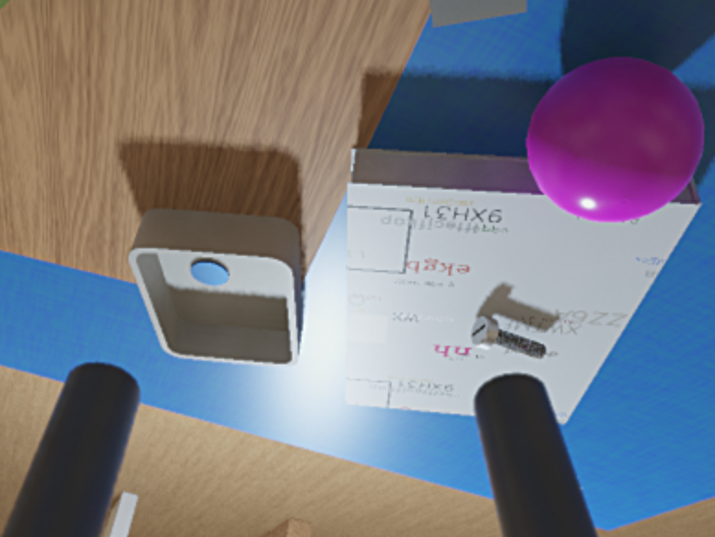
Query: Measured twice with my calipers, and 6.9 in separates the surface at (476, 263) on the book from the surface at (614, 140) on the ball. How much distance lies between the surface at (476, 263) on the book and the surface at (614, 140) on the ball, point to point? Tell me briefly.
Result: 6.9 in, as you mentioned.
